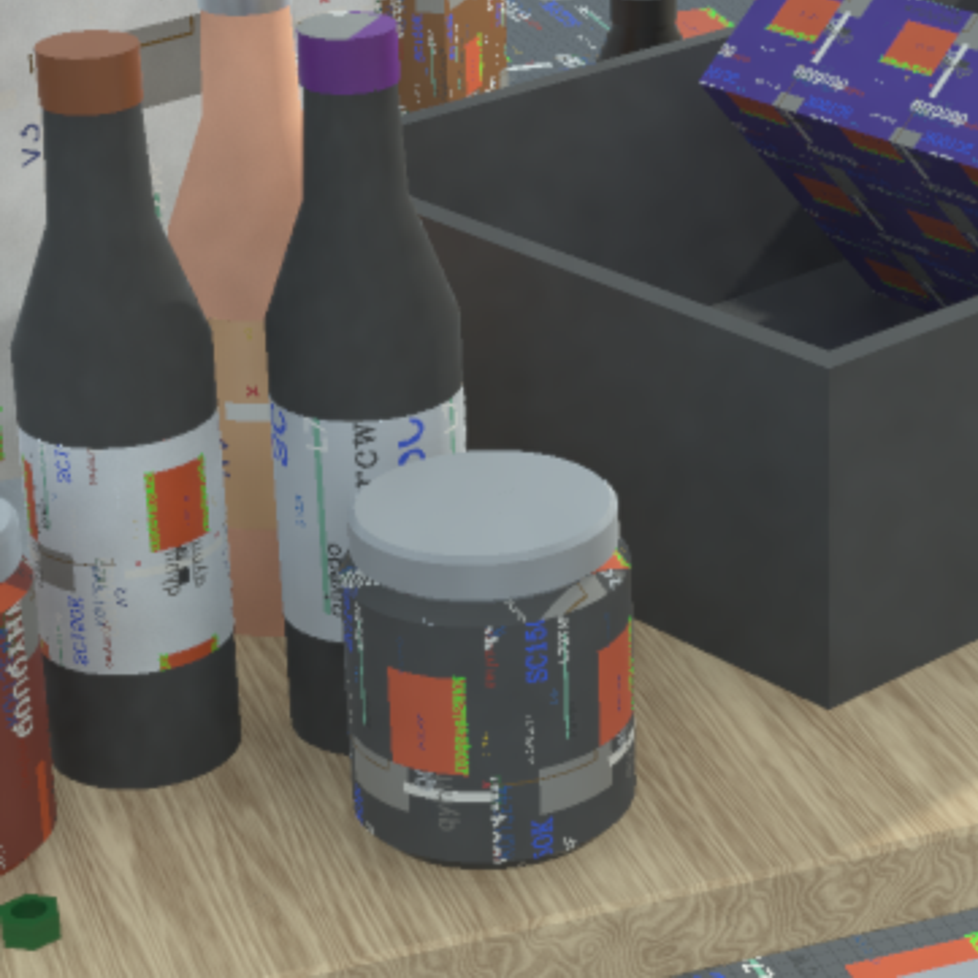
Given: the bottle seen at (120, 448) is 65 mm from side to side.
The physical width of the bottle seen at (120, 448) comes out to 65 mm.
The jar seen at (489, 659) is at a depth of 1052 mm.
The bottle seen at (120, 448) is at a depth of 1090 mm.
